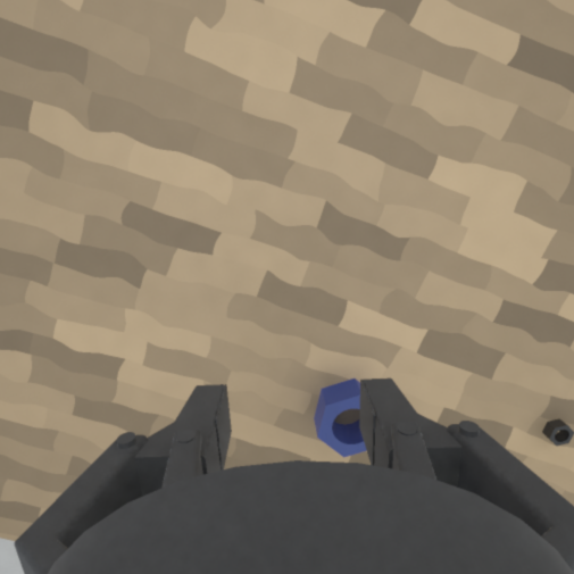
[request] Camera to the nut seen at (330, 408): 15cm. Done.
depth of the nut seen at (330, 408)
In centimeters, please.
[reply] 15cm
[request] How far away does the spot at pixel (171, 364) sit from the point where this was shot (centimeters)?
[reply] approx. 15.7cm
